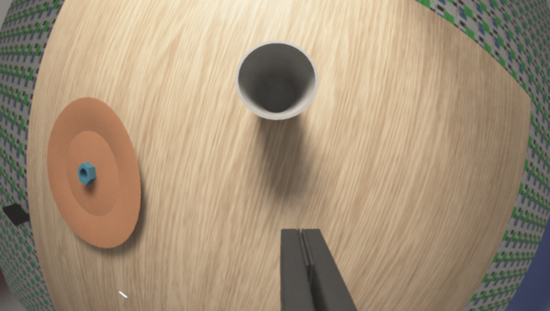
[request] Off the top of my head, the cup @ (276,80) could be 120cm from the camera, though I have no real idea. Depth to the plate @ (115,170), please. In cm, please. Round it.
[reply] Around 28cm.
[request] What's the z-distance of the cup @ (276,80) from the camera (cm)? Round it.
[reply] 27cm.
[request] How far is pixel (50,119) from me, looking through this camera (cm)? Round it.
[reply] 27cm, roughly.
